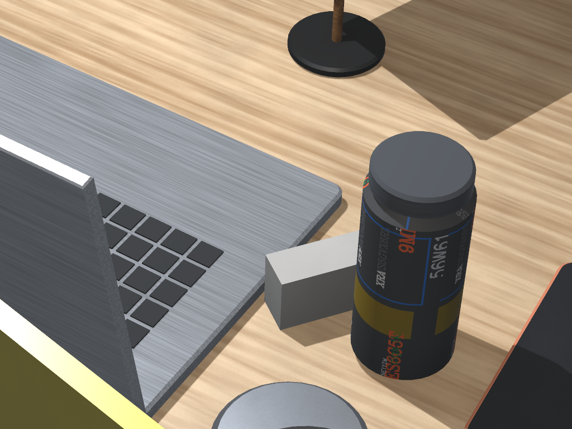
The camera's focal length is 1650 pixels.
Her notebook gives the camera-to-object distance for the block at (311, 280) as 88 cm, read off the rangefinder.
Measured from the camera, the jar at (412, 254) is 80.3 cm away.
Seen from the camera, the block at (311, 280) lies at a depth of 88 cm.
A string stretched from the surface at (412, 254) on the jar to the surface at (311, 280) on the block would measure 9.2 cm.
